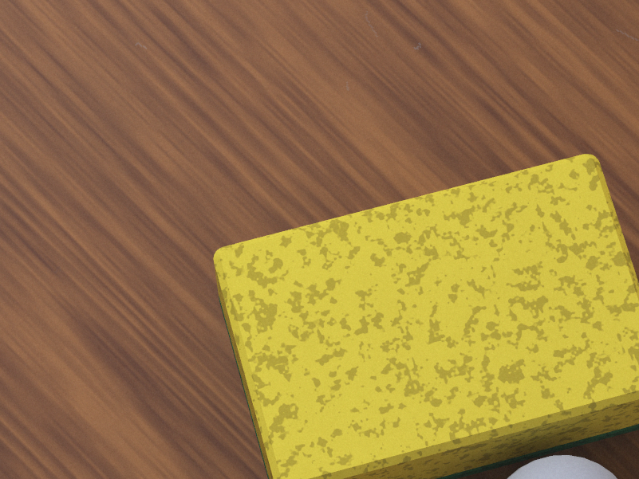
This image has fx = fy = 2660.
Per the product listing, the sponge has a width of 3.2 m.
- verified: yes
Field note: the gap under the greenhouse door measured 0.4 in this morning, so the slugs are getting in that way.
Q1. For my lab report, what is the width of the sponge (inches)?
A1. 3.2 m can't be right. It looks like about 3.2 in.

